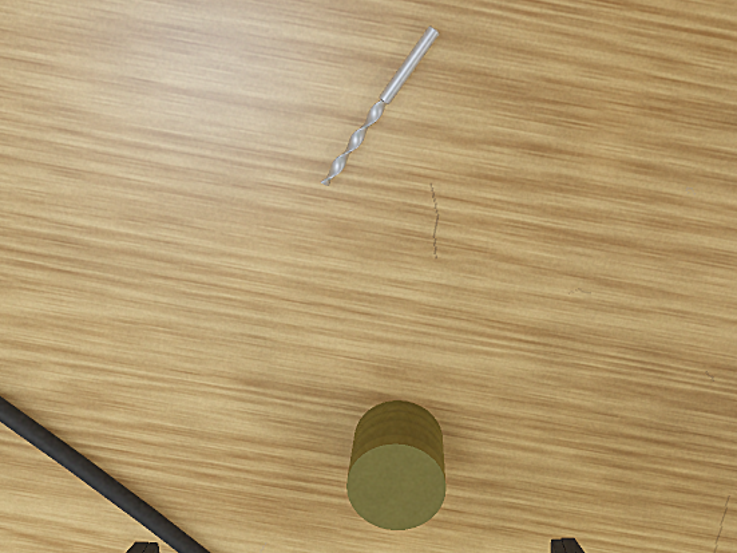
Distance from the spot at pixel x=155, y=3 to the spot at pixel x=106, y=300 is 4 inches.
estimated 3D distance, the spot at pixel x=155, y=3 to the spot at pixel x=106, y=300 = 4 inches
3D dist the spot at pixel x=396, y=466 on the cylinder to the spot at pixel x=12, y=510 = 6.3 inches
